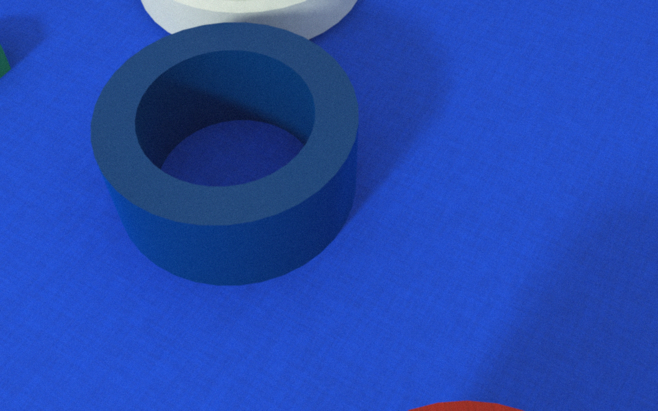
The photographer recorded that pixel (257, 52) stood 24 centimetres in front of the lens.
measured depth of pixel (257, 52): 24 centimetres
